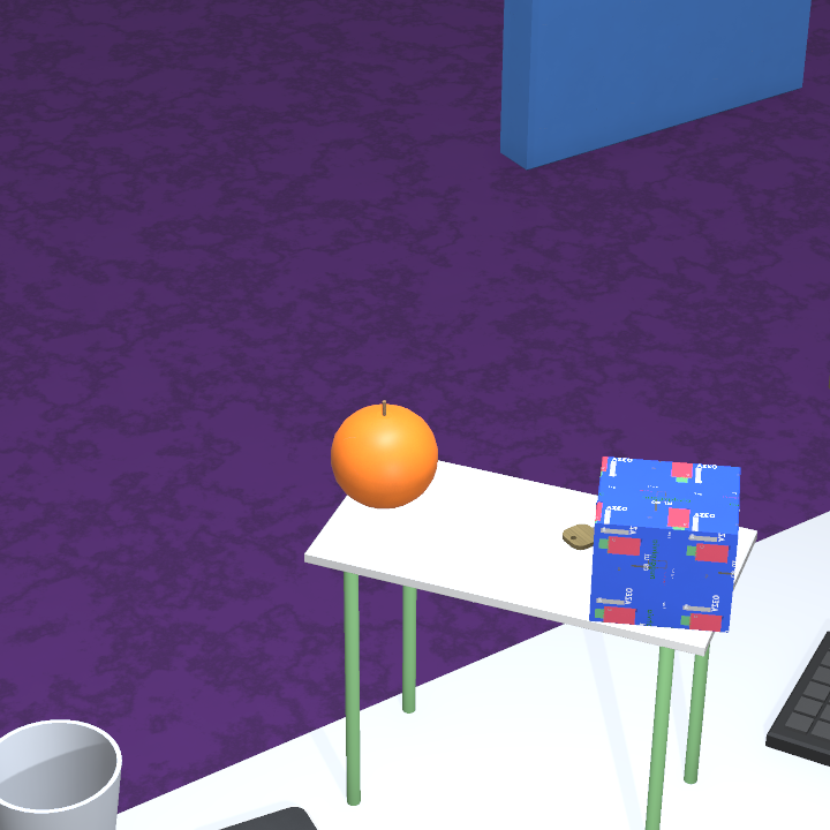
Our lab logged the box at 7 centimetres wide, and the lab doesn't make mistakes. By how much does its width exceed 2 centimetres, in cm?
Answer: That comes to 5 centimetres.
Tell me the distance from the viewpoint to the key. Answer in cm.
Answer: That's 124 centimetres.
